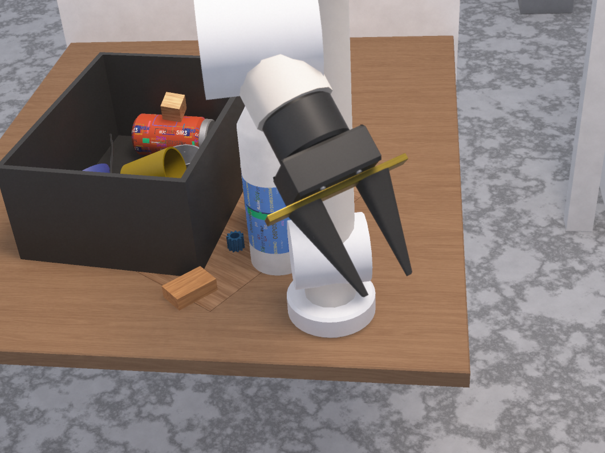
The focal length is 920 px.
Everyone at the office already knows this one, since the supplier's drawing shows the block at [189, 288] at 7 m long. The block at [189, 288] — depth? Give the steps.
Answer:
7 m can't be right, so I'll go by the picture.
True size ≈ 7.4 cm
Edge pixels: (167, 299), (212, 276)
Size in pixels = sqrt((212 - 167)^2 + (299 - 276)^2) = 51 px
Distance from the camera = focal length * true size / size in pixels = 920 * 7.4 / 51 = 133.5 cm
